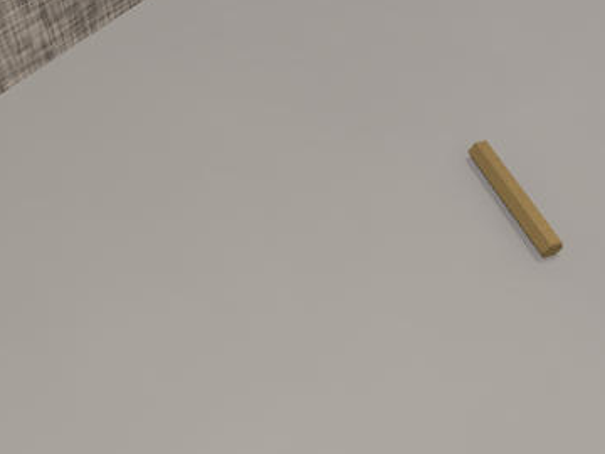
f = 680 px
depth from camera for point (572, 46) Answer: 33.1 centimetres
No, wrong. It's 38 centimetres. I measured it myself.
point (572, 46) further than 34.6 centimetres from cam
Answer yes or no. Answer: yes
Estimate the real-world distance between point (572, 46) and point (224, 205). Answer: 20.9 centimetres
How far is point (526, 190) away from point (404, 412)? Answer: 12.4 centimetres
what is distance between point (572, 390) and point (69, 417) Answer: 17.9 centimetres
